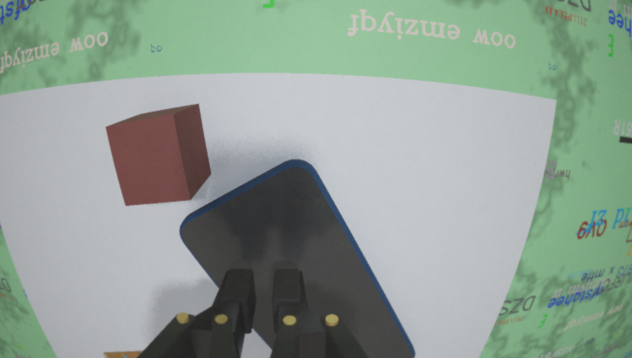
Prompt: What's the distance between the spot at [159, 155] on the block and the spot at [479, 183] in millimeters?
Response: 154 mm

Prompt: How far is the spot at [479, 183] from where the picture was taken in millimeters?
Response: 164 mm

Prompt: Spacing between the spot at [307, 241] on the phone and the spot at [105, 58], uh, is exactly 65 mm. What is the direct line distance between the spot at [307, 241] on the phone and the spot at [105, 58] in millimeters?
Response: 65 mm

